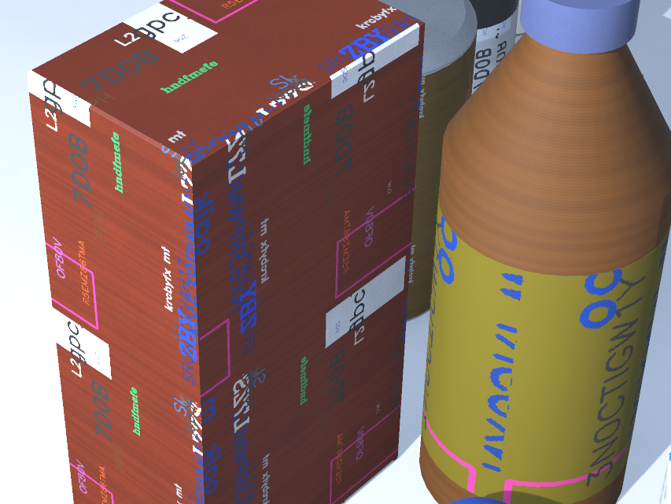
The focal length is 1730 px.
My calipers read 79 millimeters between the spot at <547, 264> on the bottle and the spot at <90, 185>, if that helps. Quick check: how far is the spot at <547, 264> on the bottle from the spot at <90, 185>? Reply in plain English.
The straight-line distance between the spot at <547, 264> on the bottle and the spot at <90, 185> is 79 millimeters.
